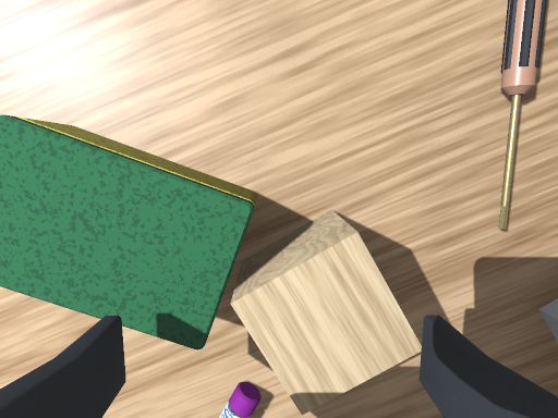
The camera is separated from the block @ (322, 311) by 113 millimeters.
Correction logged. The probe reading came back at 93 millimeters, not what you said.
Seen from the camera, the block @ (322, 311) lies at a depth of 93 millimeters.
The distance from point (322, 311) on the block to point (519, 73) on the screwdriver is 101 millimeters.
